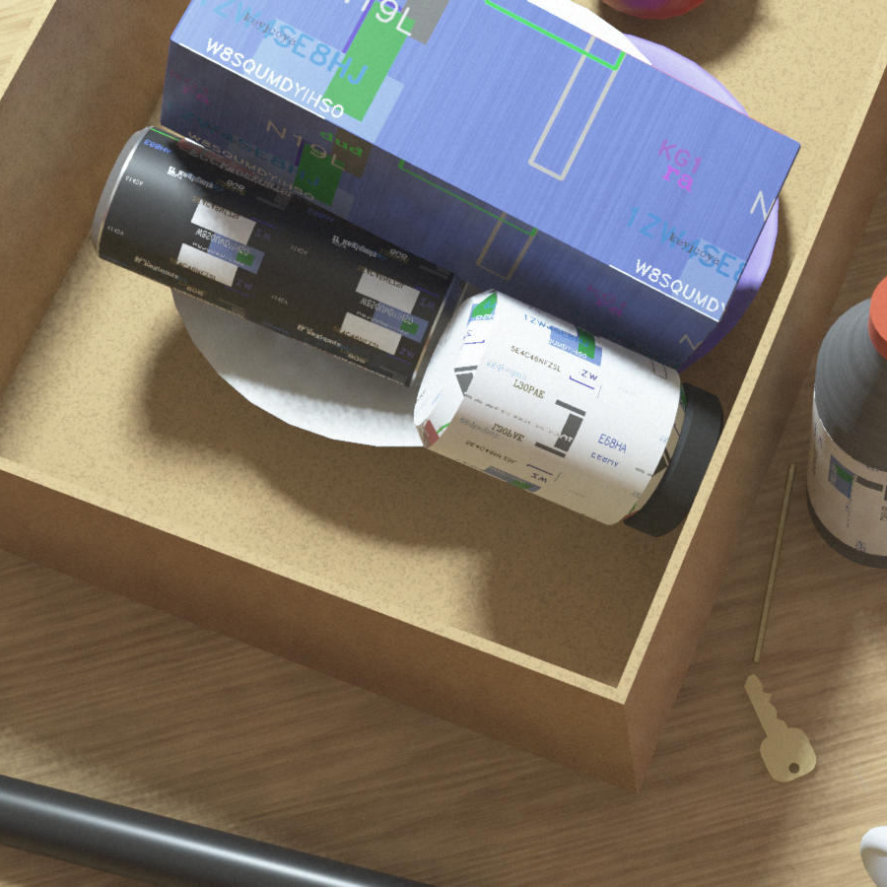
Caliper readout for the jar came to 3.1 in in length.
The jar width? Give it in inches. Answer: 1.8 in wide.
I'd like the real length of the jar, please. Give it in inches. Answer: Using the given value, 3.1 in.
